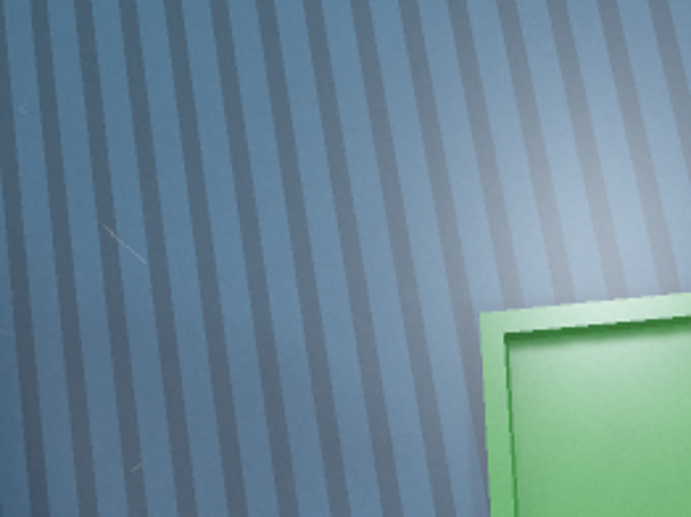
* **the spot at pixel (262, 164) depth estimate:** 13.9in.
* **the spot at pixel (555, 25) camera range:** 13.5in.
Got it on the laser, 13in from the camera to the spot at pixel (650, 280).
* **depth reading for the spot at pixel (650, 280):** 13in.
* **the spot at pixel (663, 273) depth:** 13in.
